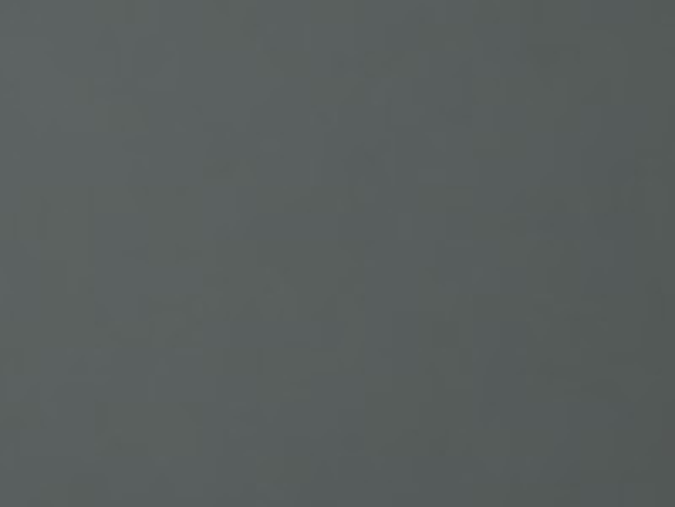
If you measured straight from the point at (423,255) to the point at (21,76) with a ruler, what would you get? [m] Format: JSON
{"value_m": 0.089}
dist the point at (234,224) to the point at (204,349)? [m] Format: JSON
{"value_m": 0.025}
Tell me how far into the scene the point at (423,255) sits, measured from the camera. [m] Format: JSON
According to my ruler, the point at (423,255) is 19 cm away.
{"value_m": 0.19}
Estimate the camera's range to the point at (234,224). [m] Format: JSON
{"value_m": 0.192}
